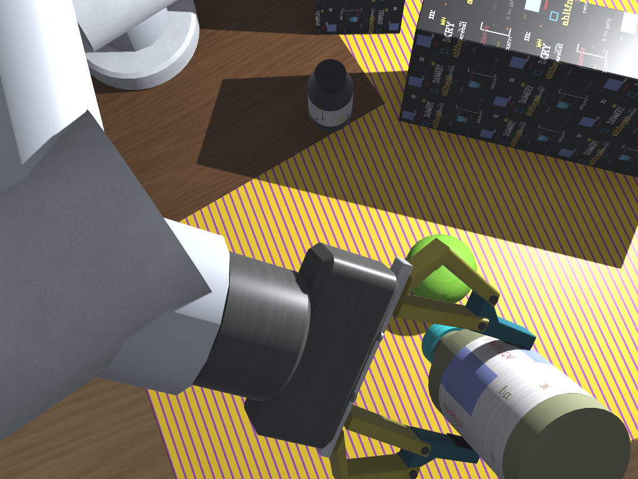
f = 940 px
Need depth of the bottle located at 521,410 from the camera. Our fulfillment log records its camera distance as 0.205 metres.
According to the information above, 0.205 metres.

